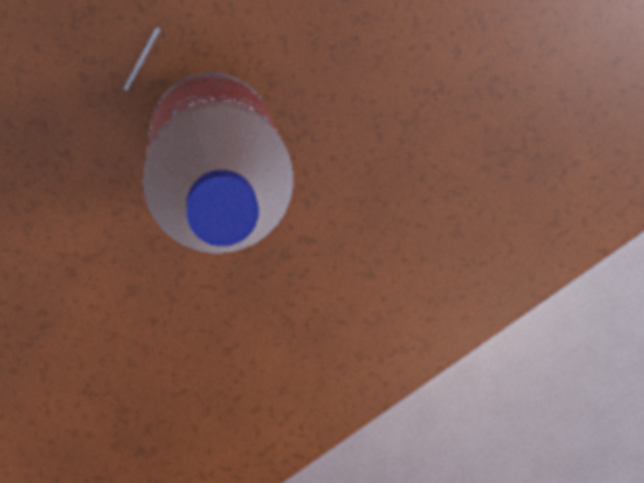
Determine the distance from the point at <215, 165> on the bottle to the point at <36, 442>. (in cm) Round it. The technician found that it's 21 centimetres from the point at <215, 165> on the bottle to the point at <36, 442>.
21
